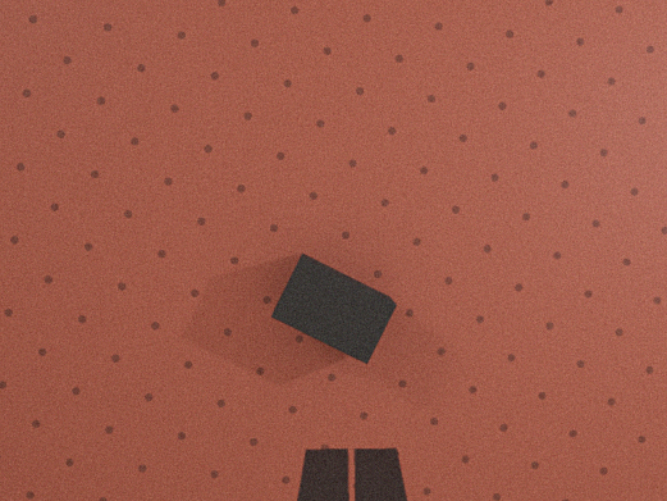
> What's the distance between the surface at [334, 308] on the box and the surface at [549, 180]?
around 16.6 cm
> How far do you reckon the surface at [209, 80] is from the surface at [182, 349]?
around 17.4 cm
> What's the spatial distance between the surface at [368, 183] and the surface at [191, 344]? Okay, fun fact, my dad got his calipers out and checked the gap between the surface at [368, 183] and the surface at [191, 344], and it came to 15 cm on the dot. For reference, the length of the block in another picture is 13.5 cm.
15 cm
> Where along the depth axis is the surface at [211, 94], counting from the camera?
around 39.3 cm
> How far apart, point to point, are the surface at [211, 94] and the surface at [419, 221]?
around 15.2 cm
